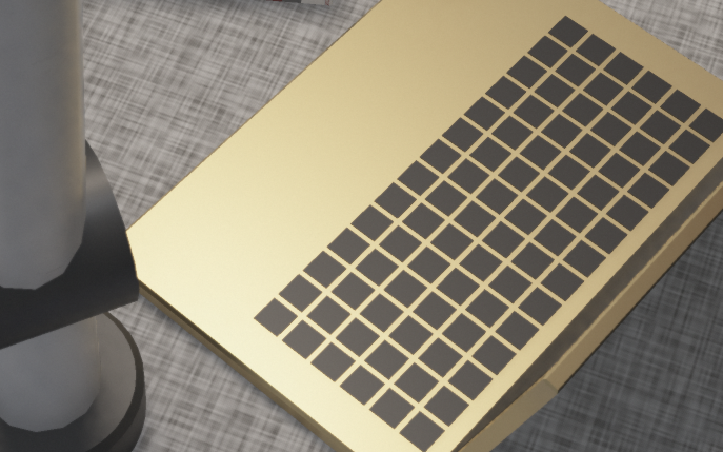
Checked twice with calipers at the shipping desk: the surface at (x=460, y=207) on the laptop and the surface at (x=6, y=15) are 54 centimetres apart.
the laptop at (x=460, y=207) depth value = 116.6 centimetres
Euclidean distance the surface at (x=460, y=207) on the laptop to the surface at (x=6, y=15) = 54 centimetres
